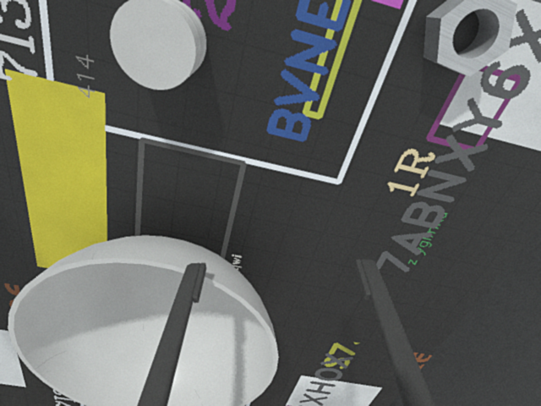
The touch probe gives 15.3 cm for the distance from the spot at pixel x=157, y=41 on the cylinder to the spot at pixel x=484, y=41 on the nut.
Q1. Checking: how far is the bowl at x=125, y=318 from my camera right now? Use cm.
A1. The camera is 26.2 cm from the bowl at x=125, y=318.

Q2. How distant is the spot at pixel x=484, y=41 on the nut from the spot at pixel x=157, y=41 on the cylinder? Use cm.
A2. 15.3 cm

